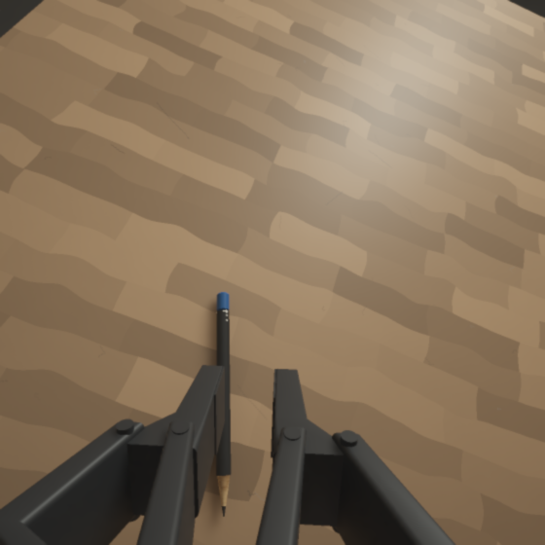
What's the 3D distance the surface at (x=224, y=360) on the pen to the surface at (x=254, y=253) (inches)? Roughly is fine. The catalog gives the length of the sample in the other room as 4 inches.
3

